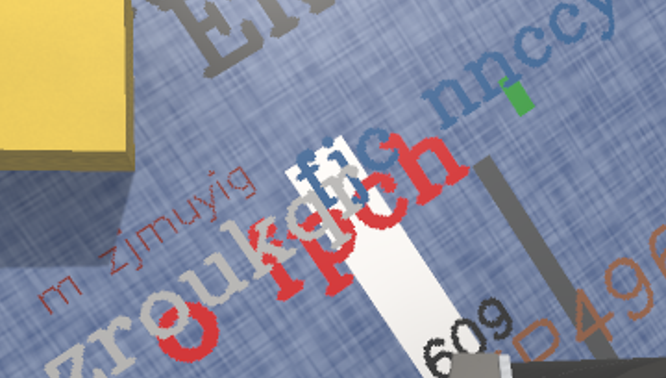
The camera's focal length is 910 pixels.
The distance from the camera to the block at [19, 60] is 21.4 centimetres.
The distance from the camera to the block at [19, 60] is 21.4 centimetres.
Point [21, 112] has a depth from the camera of 21.3 centimetres.
